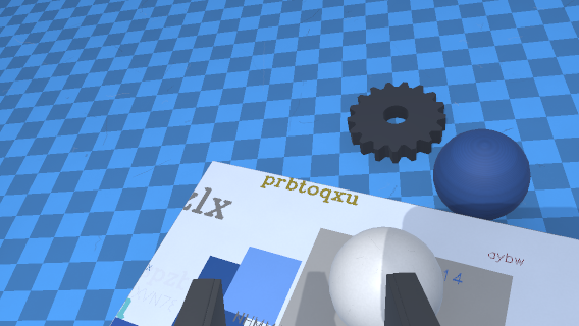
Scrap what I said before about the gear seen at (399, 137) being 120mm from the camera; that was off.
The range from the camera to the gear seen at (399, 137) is 275mm.
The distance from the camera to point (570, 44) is 309mm.
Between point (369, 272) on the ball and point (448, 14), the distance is 247mm.
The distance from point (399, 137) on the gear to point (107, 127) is 201mm.
